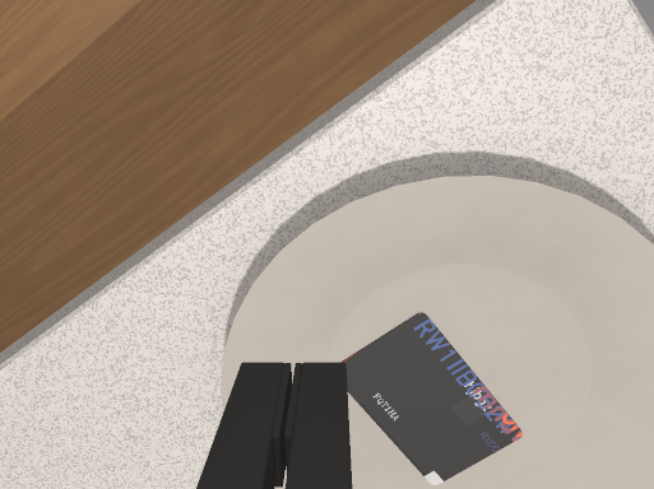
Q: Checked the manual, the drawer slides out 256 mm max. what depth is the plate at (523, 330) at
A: 357 mm, roughly.
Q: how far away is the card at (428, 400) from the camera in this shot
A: Approximately 375 mm.
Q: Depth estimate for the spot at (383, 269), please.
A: Somewhere near 344 mm.
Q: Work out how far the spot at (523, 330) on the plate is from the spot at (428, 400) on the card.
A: About 57 mm, straight-line.
